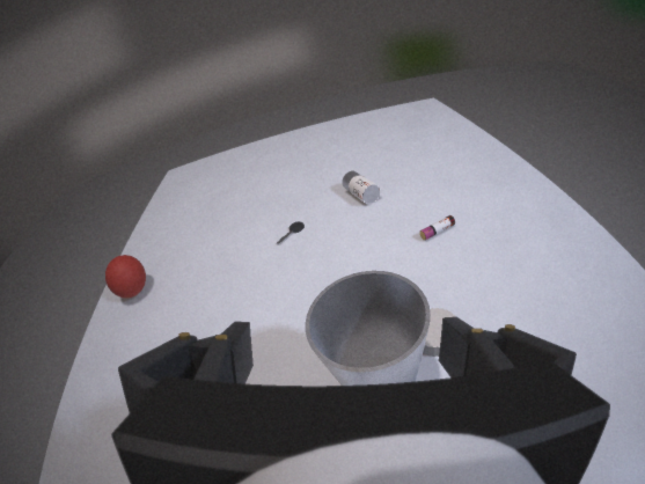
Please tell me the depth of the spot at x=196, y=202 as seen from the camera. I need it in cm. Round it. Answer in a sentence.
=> That's 66 centimeters.
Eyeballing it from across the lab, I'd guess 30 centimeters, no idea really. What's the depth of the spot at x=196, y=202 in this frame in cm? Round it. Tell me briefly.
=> Roughly 66 centimeters from the viewpoint.
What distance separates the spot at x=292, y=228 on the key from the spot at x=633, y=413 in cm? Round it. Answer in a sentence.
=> It's about 48 centimeters.
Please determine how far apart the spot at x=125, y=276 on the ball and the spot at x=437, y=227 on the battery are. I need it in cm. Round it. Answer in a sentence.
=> My estimate is 43 centimeters.
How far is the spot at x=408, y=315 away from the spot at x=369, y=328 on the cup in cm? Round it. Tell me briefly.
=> ~4 centimeters
